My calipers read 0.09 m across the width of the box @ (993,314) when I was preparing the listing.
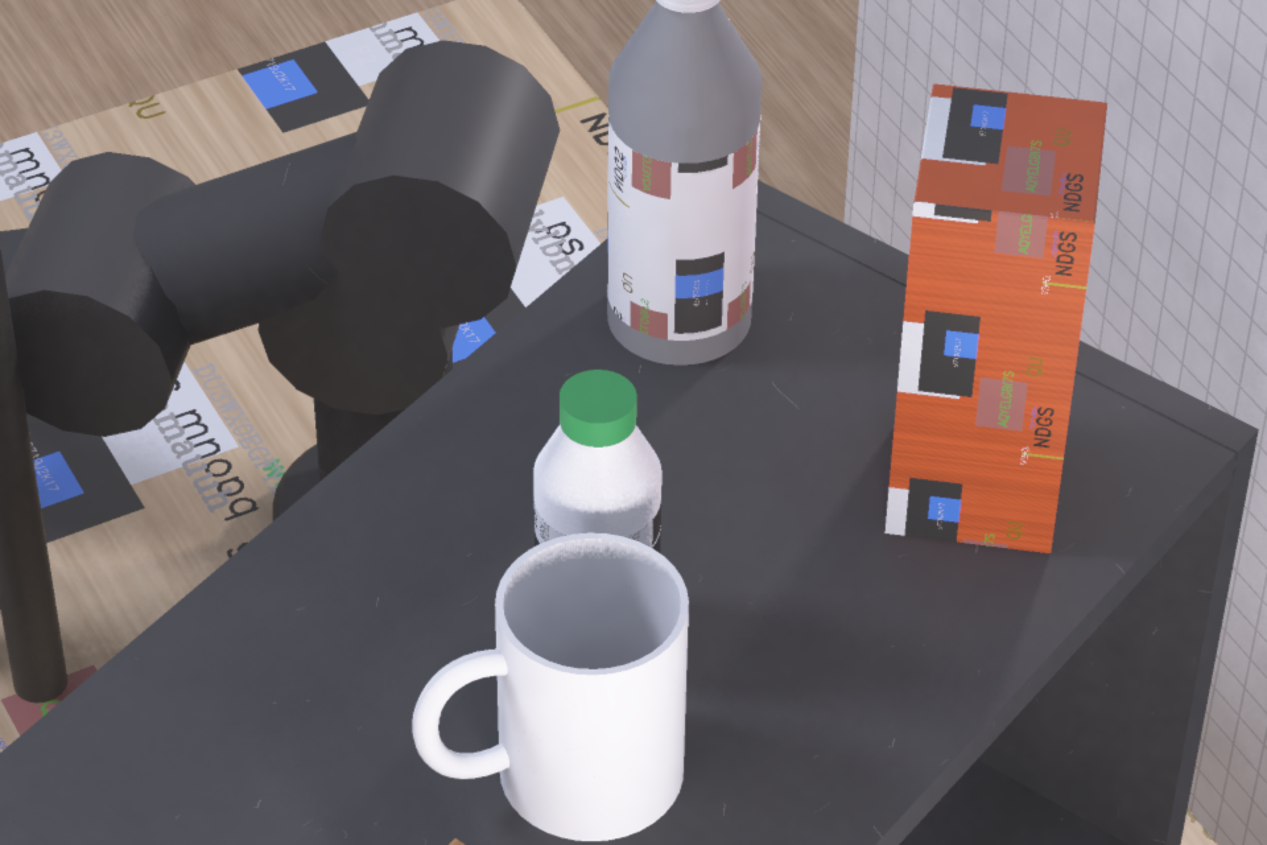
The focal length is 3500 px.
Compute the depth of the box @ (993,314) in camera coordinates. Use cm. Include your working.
True size = 9.0 cm (from the question)
Opposite edges: (904, 308), (1080, 328)
Size in pixels = √((1080 - 904)² + (328 - 308)²) = 177 px
Depth = focal length × true size / size in pixels = 3500 × 9.0 / 177 = 178.0 cm
